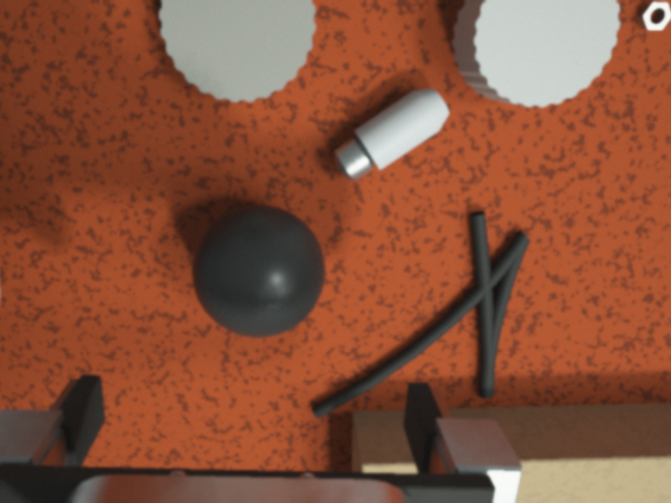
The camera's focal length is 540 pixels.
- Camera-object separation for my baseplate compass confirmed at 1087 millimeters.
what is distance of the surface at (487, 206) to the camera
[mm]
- I'd say 257 millimeters.
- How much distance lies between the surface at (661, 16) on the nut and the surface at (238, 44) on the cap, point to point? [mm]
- I get 173 millimeters.
